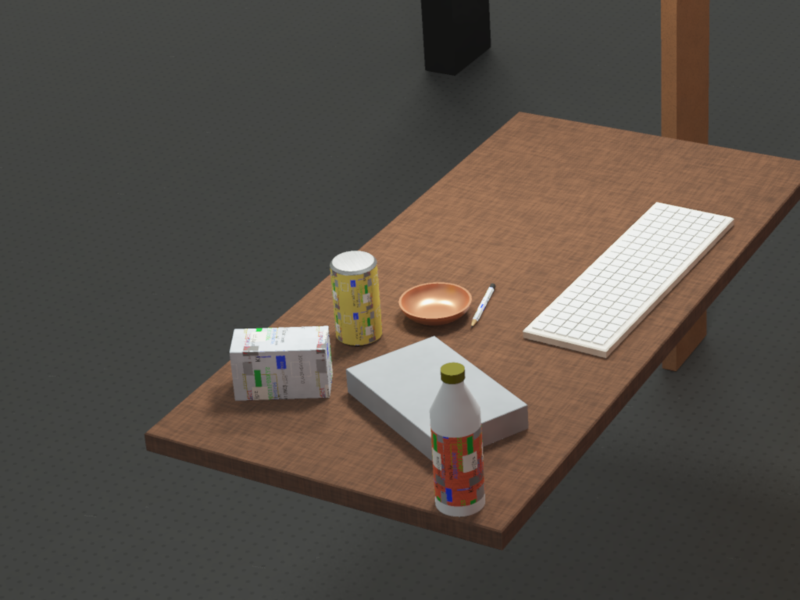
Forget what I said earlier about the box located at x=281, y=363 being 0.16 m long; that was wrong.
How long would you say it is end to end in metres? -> 0.13
